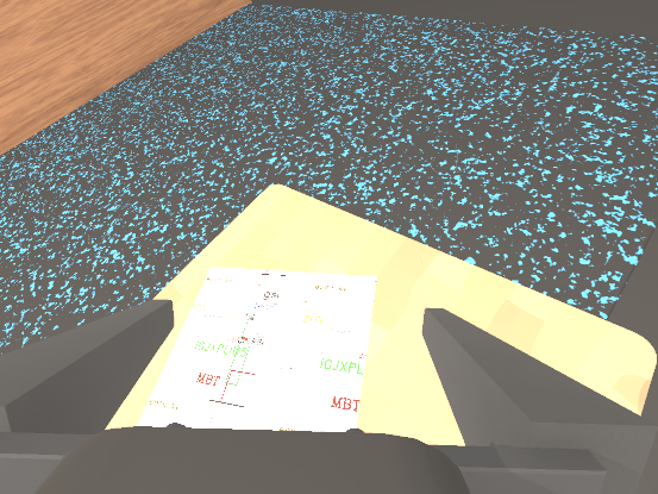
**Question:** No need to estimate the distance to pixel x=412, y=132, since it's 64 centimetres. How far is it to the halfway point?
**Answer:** 32 centimetres

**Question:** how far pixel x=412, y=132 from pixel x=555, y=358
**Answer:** 44.1 centimetres

